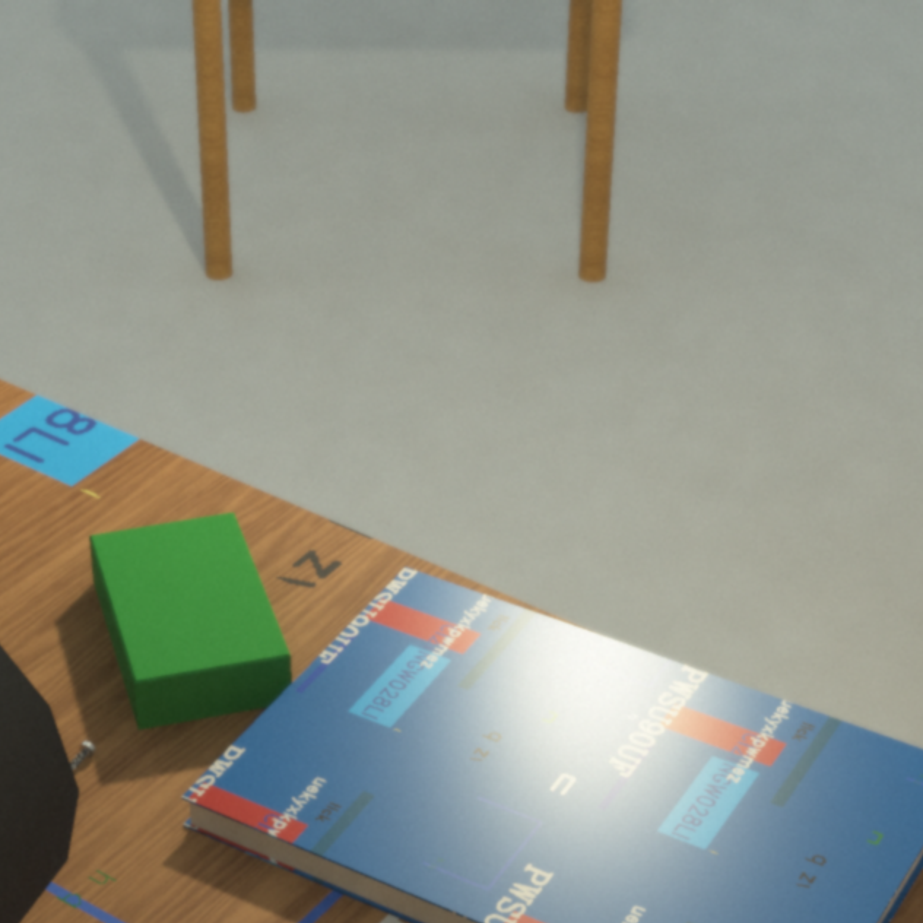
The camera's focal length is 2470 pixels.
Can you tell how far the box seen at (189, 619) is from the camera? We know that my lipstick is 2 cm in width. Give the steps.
Actual size ≈ 5.9 cm
Edge pixels: (111, 641), (266, 594)
Apparent size = √((266 − 111)² + (641 − 594)²) = 162 px
Depth = focal length × actual size / apparent size = 2470 × 5.9 / 162 = 90.0 cm
